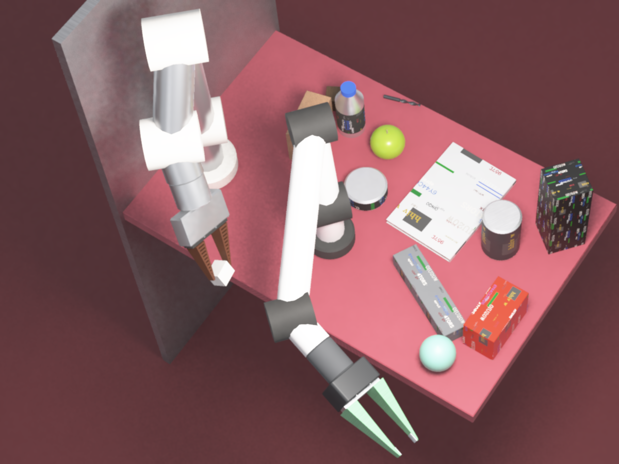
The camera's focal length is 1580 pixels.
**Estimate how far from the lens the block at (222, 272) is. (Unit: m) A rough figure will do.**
2.9 meters

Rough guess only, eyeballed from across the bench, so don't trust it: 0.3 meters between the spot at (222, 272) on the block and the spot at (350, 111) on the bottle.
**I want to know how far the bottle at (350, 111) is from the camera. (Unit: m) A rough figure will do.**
3.1 meters

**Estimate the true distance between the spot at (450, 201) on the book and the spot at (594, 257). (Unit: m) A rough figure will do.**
0.8 meters

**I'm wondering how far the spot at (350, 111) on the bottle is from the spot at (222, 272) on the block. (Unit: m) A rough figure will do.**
0.5 meters

